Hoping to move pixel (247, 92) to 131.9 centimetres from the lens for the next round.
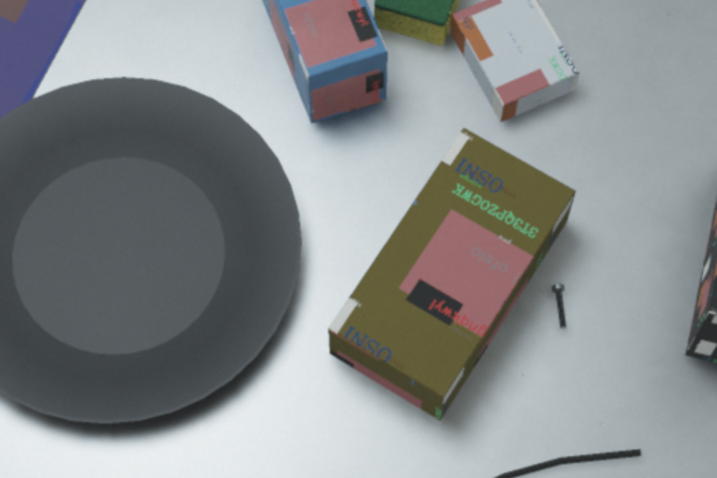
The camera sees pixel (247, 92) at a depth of 129.7 centimetres.
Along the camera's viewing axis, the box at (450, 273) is 118.1 centimetres out.
